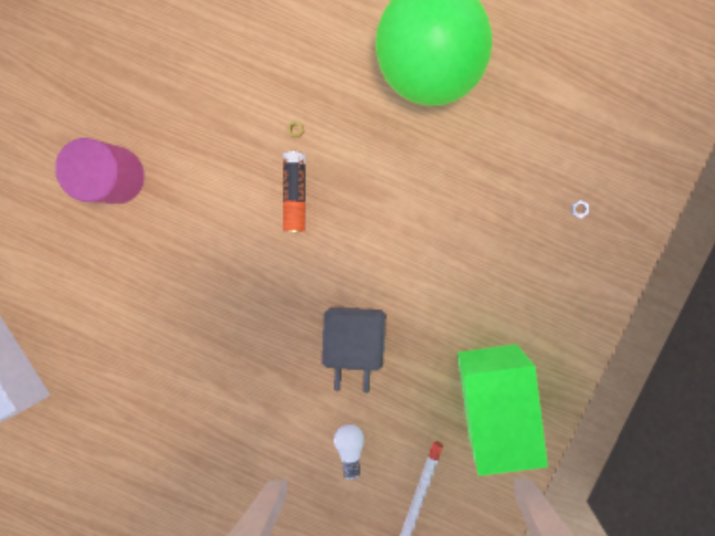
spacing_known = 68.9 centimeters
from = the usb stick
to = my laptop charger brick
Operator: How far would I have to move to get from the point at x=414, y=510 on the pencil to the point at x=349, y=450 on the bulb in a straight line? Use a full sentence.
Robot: The distance from the point at x=414, y=510 on the pencil to the point at x=349, y=450 on the bulb is 6.4 centimeters.
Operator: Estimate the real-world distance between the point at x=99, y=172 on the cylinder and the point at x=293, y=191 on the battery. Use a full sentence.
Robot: Between the point at x=99, y=172 on the cylinder and the point at x=293, y=191 on the battery, the distance is 11.4 centimeters.
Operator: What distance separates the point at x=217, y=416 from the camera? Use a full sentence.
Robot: Seen from the camera, the point at x=217, y=416 lies at a depth of 37.1 centimeters.
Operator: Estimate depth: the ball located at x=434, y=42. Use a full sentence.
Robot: Seen from the camera, the ball located at x=434, y=42 lies at a depth of 27.2 centimeters.
